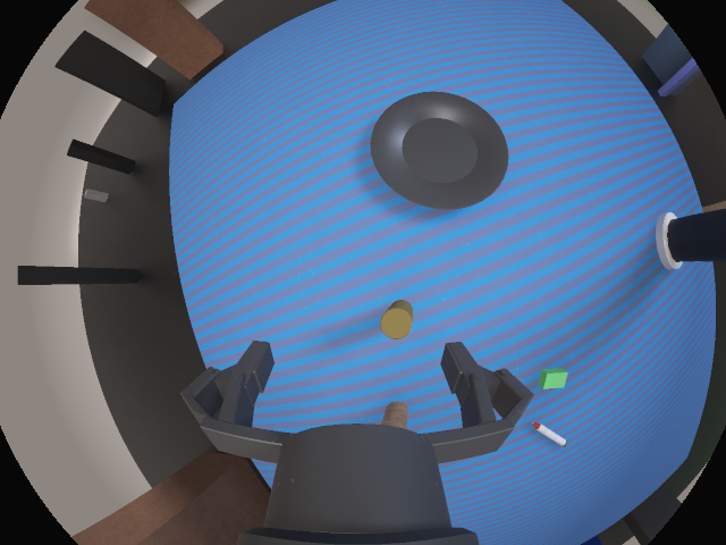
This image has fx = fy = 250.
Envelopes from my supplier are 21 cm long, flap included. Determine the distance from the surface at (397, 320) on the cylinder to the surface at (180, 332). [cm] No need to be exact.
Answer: 162 cm
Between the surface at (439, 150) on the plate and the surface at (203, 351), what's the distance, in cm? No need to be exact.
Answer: 45 cm
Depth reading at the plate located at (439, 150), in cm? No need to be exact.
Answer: 25 cm
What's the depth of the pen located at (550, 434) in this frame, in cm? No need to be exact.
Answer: 20 cm
